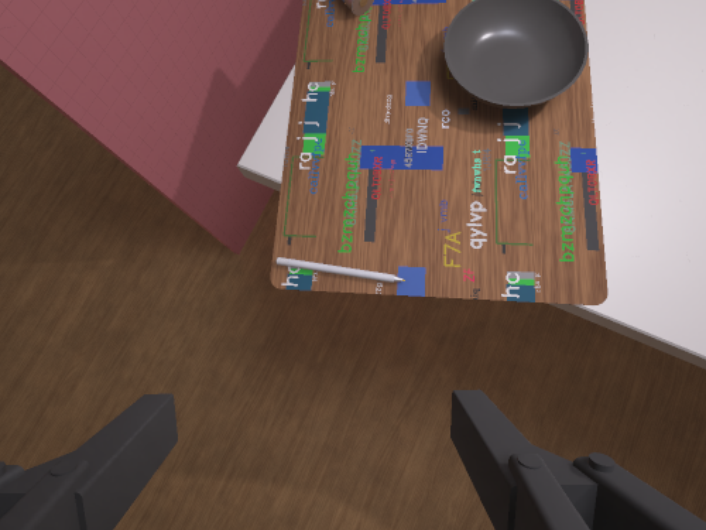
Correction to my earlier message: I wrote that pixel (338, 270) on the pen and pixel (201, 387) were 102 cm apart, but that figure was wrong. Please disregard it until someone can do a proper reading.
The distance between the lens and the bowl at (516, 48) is 44.2 cm.
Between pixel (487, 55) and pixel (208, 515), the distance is 113.2 cm.
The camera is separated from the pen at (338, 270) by 38.3 cm.
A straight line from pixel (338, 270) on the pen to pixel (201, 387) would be 83.5 cm long.
